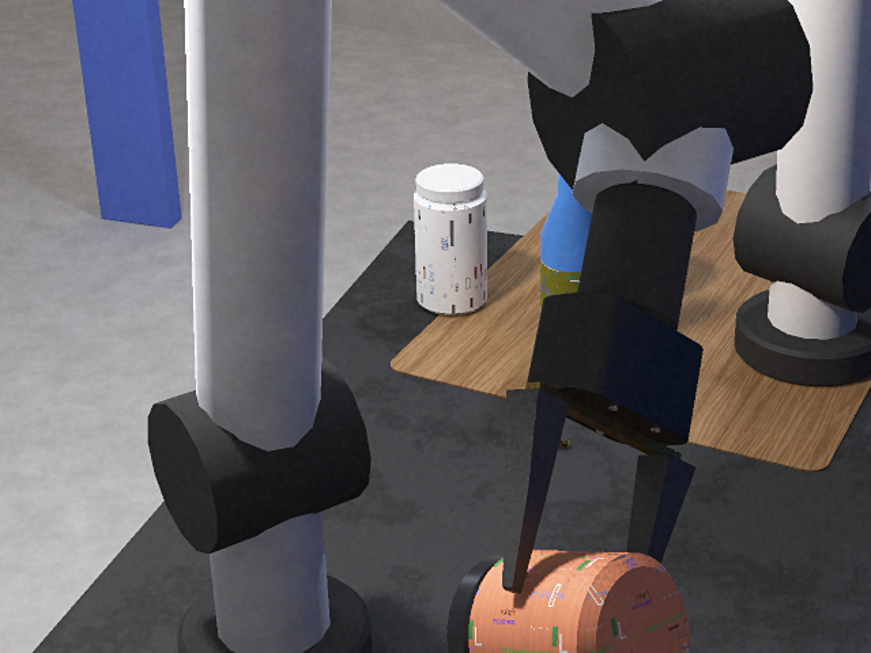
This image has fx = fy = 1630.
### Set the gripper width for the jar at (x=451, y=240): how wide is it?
0.2 ft.

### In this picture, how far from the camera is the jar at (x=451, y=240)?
5.1 ft.

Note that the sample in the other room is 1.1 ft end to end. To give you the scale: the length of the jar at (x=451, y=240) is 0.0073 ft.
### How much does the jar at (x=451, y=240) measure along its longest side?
About 0.5 ft, going by the photo. Is 0.0073 ft a typo?

